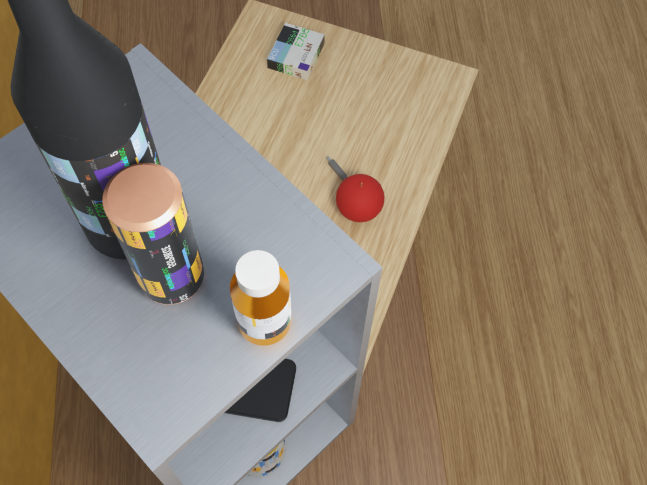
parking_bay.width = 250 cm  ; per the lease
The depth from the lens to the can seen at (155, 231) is 54 cm.
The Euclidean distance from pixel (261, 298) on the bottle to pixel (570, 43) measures 189.5 cm.
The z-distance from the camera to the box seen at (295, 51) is 137.1 cm.
